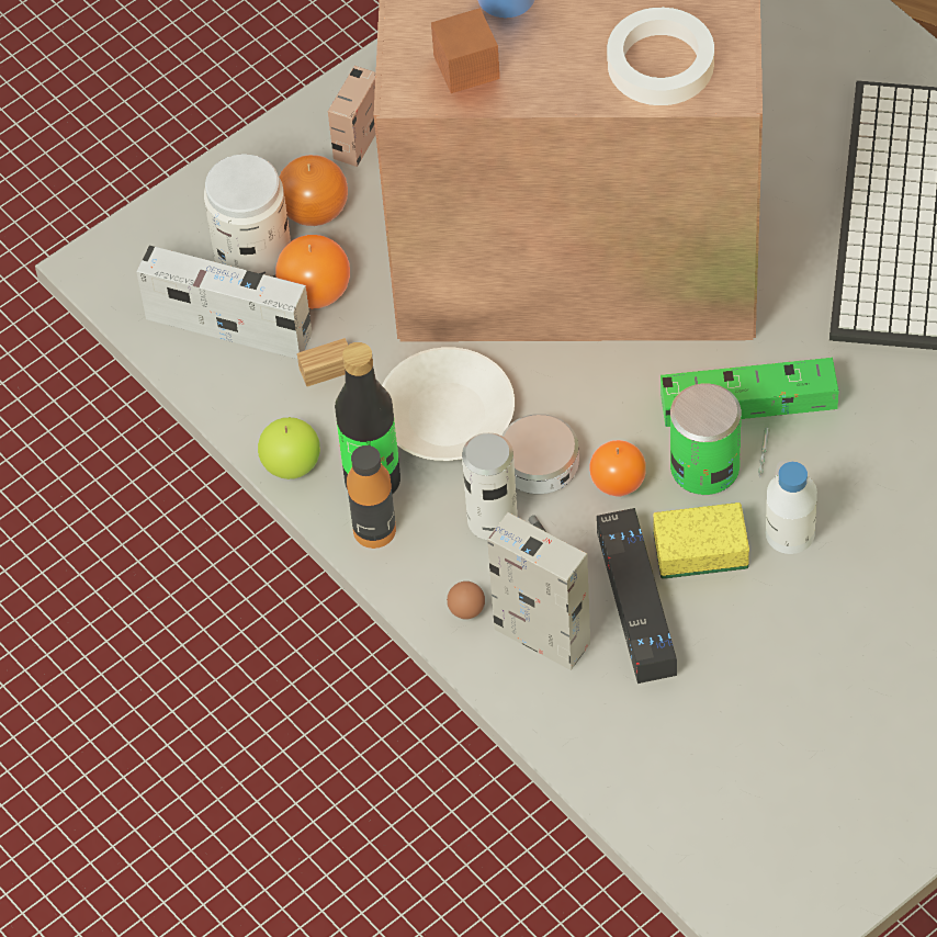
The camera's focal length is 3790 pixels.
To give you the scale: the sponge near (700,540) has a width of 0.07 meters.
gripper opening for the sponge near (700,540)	0.07 meters
